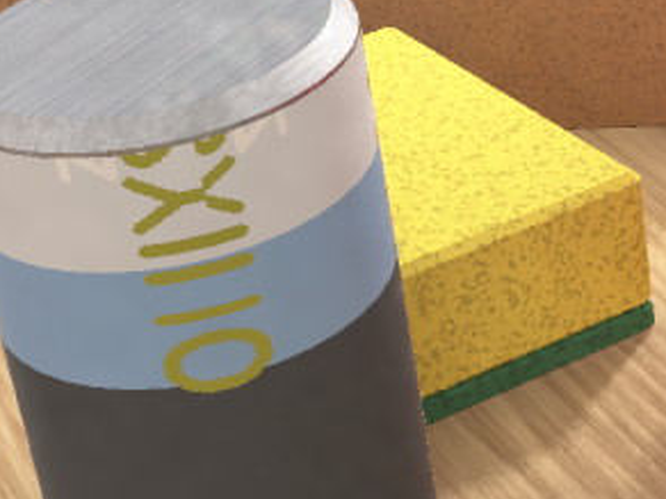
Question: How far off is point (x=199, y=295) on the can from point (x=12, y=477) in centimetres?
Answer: ~11.9 cm.

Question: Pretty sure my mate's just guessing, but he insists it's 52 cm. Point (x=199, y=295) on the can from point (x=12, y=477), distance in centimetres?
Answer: ~11.9 cm.

